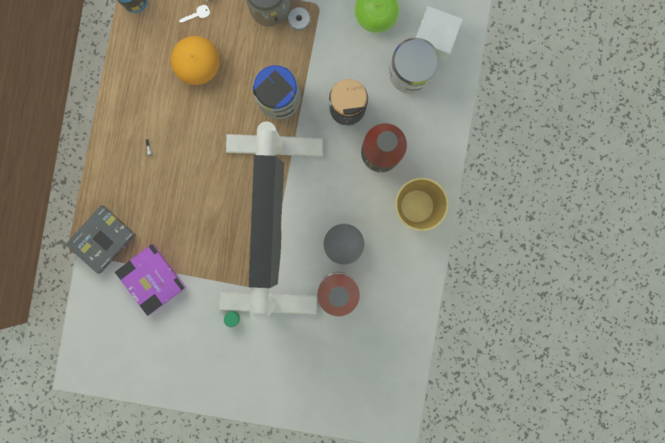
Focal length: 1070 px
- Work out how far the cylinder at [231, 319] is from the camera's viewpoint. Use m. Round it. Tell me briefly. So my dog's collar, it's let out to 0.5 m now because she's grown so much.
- The z-distance from the camera to the cylinder at [231, 319] is 1.7 m.
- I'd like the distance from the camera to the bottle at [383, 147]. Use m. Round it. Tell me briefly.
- The bottle at [383, 147] is at a depth of 1.6 m.
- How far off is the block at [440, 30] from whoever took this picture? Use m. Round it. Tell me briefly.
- Seen from the camera, the block at [440, 30] lies at a depth of 1.7 m.
